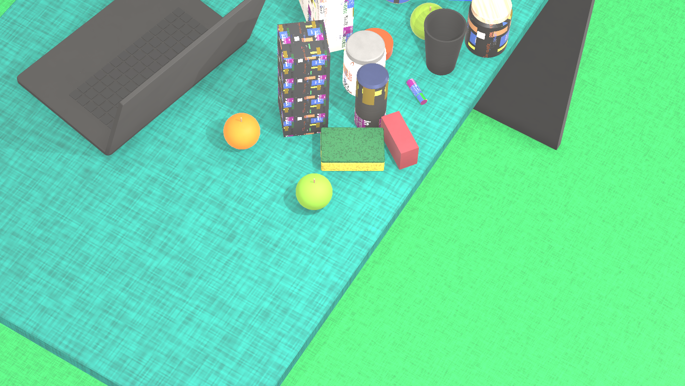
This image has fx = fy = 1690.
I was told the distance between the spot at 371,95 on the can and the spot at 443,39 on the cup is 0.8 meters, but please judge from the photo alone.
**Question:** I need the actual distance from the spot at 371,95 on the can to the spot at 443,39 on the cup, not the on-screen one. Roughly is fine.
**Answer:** 0.2 meters.

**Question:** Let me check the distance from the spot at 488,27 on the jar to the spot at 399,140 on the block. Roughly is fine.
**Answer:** 0.3 meters.

